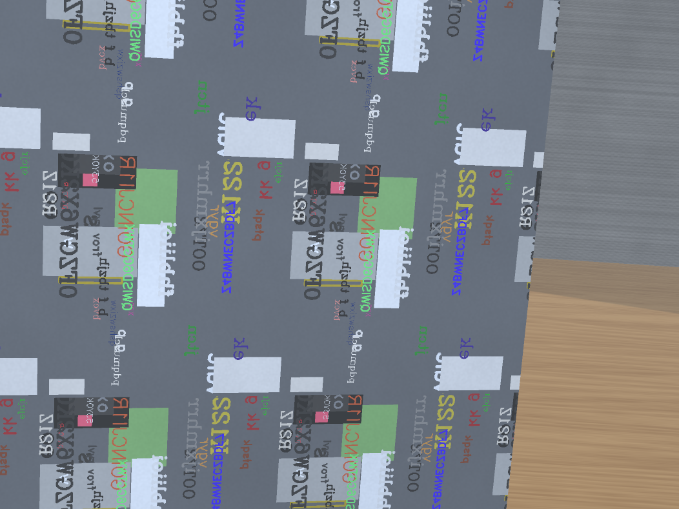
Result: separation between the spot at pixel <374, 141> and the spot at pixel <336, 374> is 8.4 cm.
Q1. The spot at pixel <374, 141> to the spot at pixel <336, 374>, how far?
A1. 8.4 cm.

